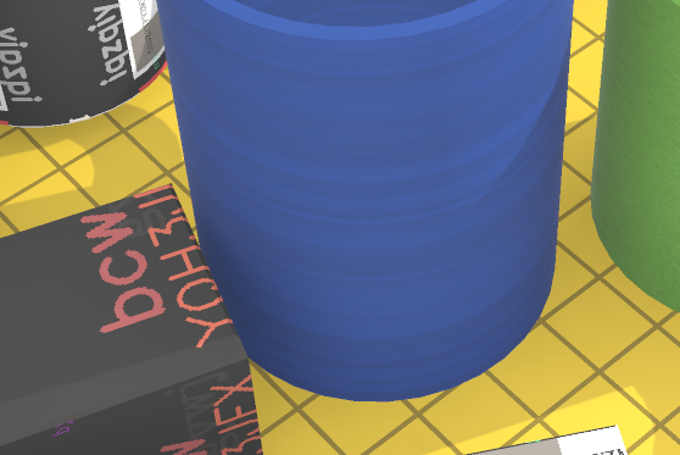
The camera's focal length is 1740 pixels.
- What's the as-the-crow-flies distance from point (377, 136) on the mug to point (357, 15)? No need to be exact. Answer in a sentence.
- They're about 8 cm apart.
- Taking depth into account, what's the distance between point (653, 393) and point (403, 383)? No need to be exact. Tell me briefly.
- 5 cm or so.
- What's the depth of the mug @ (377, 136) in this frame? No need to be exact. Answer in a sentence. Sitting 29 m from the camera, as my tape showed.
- It looks closer to 29 cm, so I'd double-check that 29 m.
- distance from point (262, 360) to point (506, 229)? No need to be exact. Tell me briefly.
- Roughly 6 cm in a straight line.
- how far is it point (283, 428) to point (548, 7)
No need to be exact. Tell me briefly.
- 11 cm
